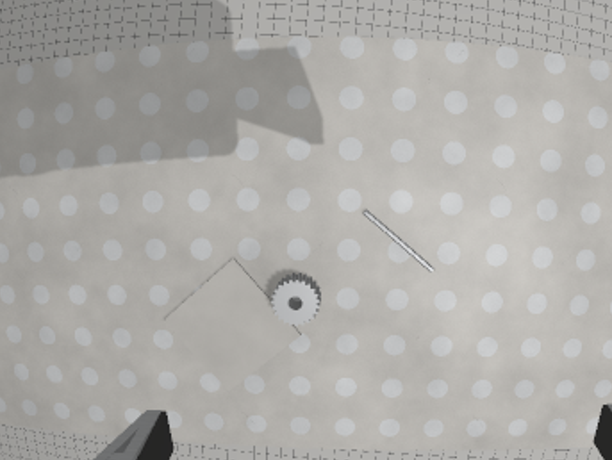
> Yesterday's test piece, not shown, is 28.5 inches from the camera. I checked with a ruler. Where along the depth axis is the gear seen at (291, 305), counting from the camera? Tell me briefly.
Maybe 15.1 inches.
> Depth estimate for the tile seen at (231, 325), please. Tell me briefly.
Roughly 15.9 inches from the viewpoint.
